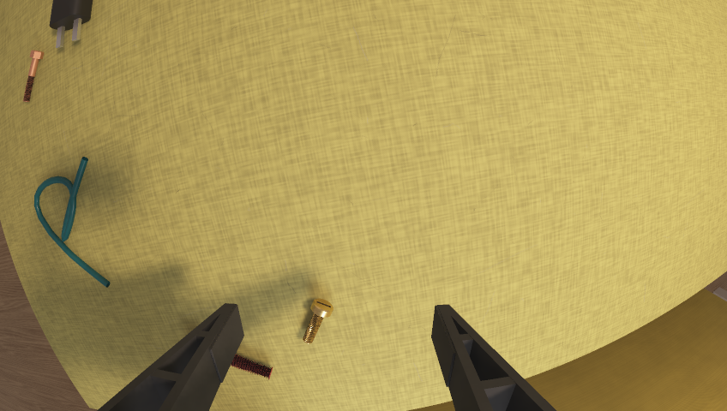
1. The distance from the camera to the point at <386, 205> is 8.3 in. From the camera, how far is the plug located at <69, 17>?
5.8 in
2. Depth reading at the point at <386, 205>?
8.3 in
